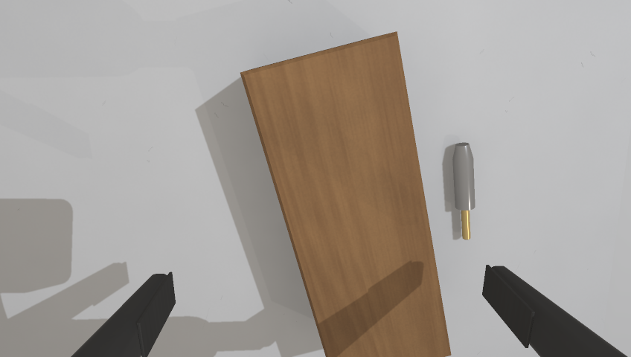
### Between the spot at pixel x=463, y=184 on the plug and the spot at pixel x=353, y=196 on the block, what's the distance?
Close to 6.7cm.

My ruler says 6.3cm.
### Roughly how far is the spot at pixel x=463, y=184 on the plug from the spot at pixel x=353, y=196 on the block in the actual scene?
From what you told me, 6.3cm.

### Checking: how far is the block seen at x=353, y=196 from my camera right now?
Depth: 13.5cm.

